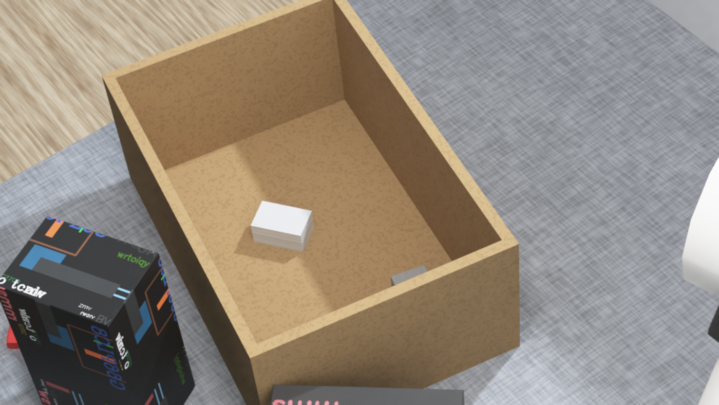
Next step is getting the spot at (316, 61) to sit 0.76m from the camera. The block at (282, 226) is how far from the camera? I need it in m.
Looks like 1.27m.
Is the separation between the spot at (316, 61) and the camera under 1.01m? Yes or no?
no
